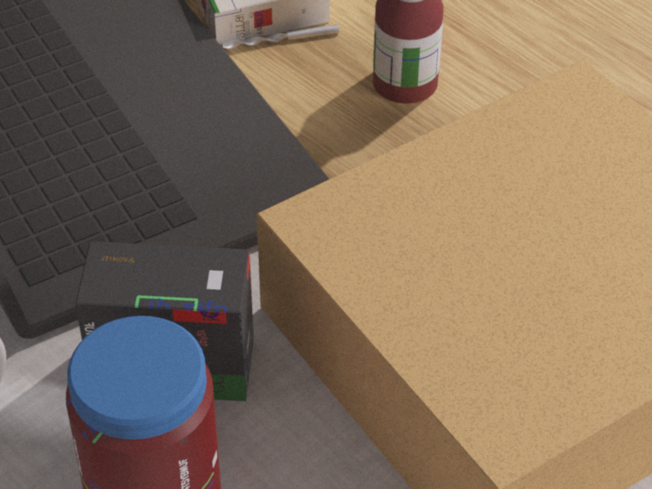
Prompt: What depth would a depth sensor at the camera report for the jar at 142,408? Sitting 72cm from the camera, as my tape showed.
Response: 72cm

